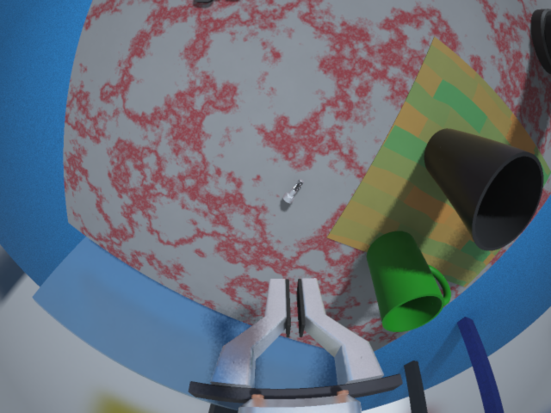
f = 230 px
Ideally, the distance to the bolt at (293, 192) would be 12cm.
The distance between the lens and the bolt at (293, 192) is 23cm.
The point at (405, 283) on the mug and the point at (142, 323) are 46cm apart.
